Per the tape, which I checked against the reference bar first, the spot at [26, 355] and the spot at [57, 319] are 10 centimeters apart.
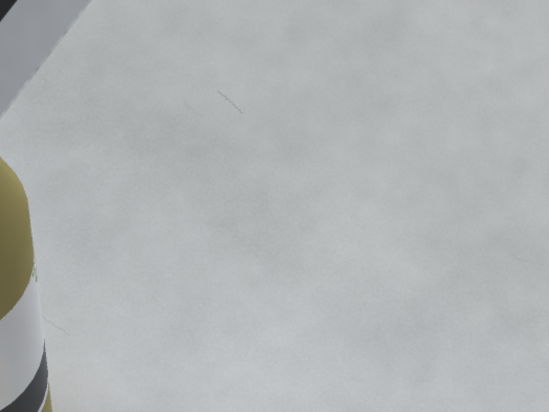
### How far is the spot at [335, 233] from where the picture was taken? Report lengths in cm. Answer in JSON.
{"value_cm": 88}

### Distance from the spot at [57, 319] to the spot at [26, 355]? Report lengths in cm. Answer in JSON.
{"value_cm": 10}

